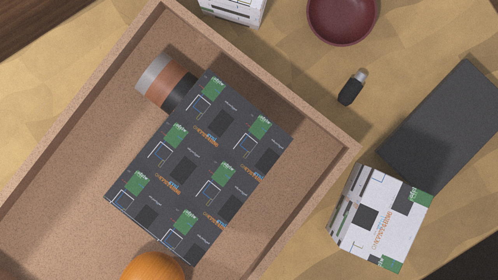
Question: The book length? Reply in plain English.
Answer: Along its longest axis, the book measures 18.8 cm.

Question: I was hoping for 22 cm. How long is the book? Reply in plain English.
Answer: The longest visible dimension of the book is 18.8 cm.

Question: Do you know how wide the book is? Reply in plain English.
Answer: The book has a width of 12.8 cm.

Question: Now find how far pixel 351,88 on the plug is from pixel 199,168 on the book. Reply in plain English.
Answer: A straight line from pixel 199,168 on the book to pixel 351,88 on the plug would be 22.3 cm long.

